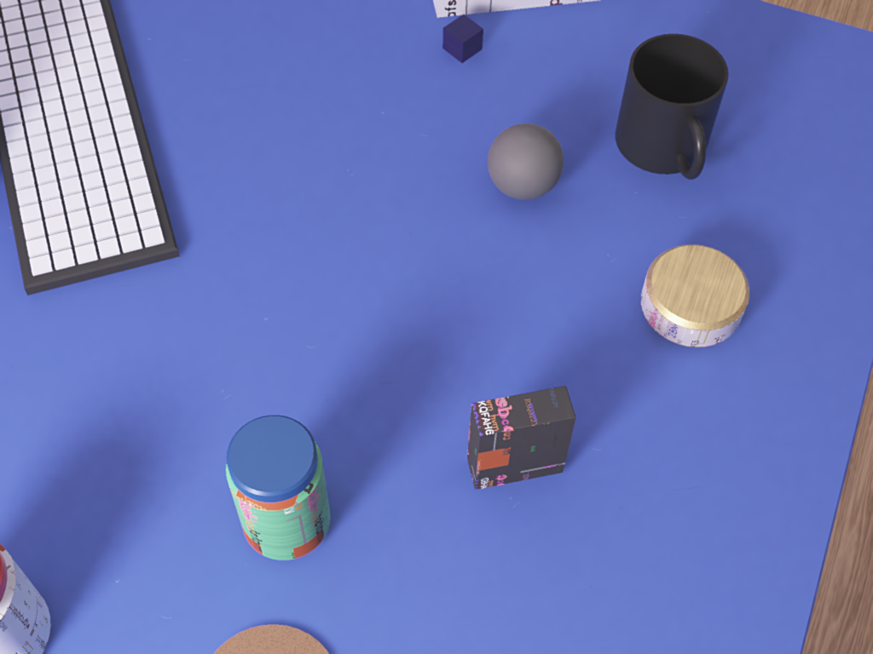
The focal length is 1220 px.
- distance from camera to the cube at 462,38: 115.3cm
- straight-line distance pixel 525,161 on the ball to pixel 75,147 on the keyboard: 40.3cm
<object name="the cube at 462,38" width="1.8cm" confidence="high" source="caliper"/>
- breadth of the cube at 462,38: 1.8cm
